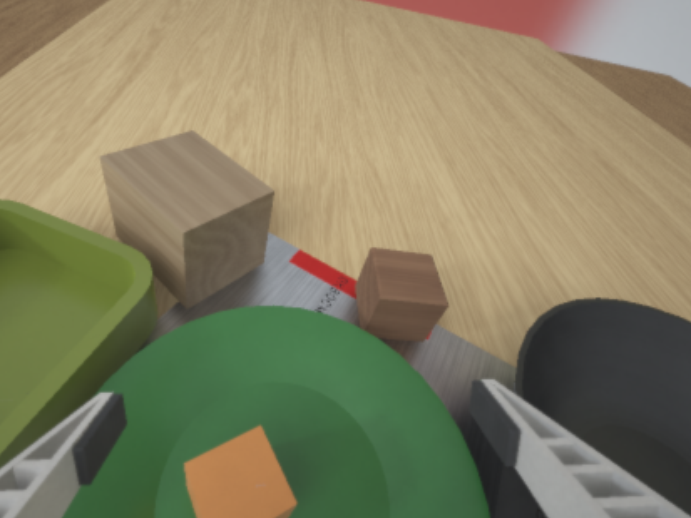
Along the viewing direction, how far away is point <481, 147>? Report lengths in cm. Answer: about 44.7 cm
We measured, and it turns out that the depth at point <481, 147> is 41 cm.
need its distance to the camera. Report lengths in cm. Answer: 41 cm
